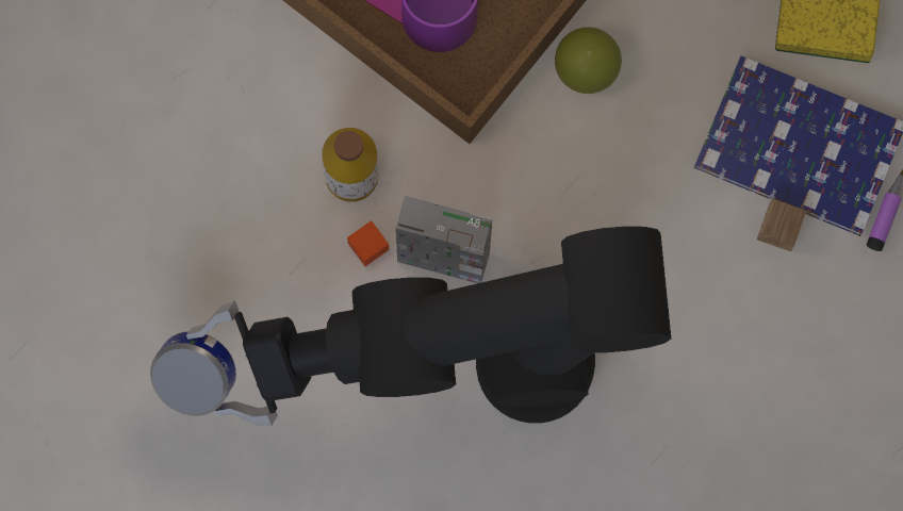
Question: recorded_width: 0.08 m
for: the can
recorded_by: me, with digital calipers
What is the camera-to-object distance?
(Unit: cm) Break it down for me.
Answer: Actual span ~ 8.0 cm (from the question)
Opposite edges: (158, 350), (226, 395)
Apparent span = sqrt((226 - 158)**2 + (395 - 350)**2) = 82 px
Focal length ~ 3560 px
Depth = focal length * actual span / apparent span = 3560 * 8.0 / 82 = 347.3 cm
